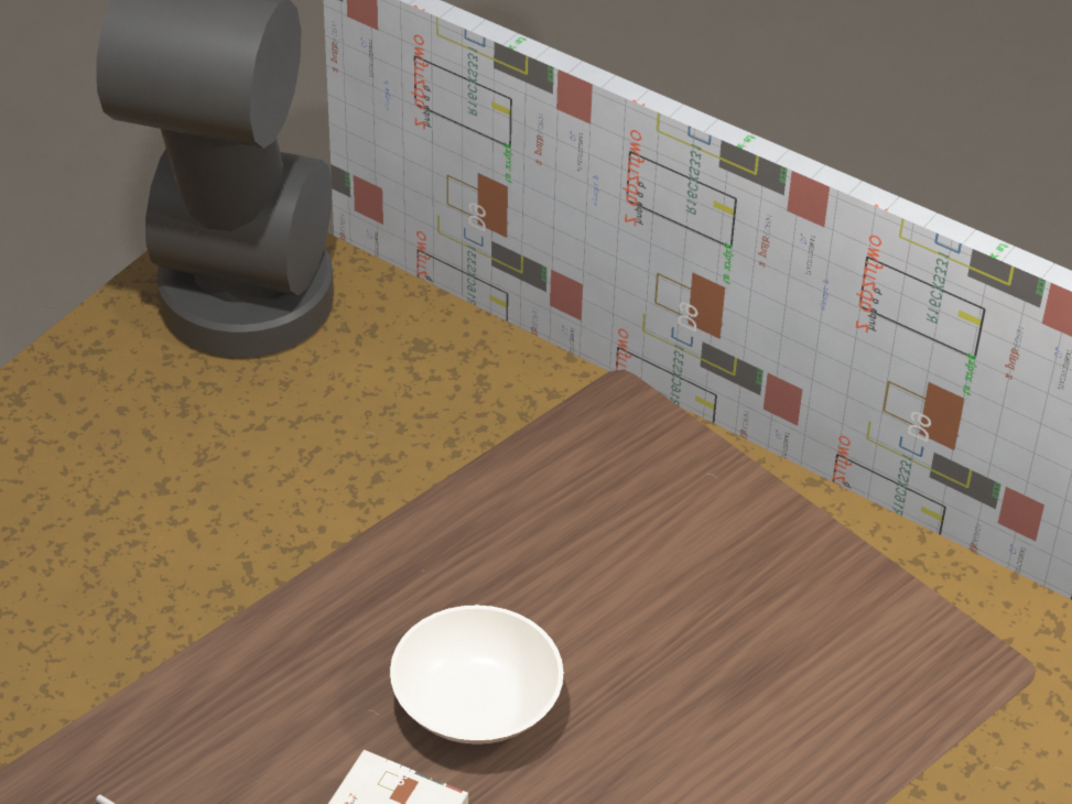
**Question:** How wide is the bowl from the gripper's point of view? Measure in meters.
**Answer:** 0.11 meters, roughly.

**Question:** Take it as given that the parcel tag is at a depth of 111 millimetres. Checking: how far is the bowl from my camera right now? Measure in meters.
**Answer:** I'd say 1.71 meters.

